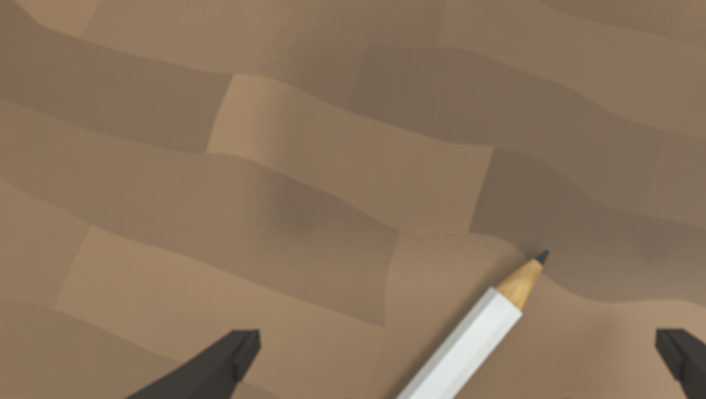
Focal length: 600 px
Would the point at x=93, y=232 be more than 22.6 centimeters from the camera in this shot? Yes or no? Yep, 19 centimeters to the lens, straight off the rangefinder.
no
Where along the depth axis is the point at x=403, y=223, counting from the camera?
16.8 centimeters
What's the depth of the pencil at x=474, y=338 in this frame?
14.8 centimeters
